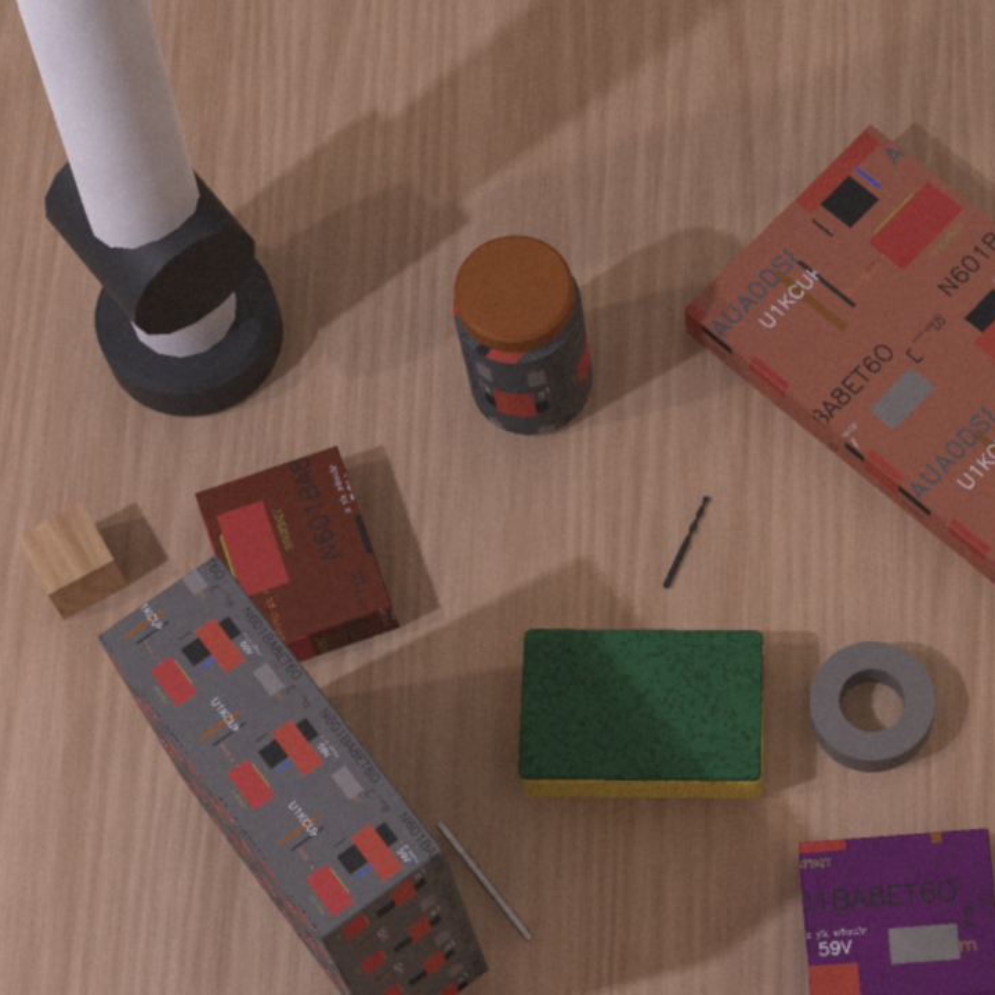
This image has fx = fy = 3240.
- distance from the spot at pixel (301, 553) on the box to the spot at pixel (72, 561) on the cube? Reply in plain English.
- I get 0.11 m.
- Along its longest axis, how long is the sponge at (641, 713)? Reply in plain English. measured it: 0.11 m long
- It's 0.11 m long.
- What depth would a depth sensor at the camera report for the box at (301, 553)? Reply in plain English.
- The depth is 1.51 m.
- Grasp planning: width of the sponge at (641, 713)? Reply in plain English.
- 0.08 m
